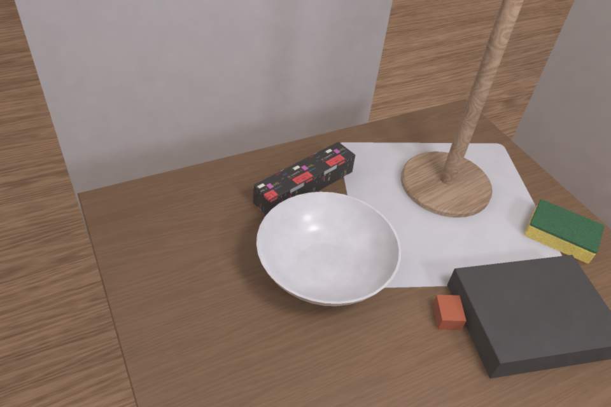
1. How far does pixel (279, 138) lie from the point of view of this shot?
134.5 centimetres
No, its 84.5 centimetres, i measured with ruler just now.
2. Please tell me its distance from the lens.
84.5 centimetres
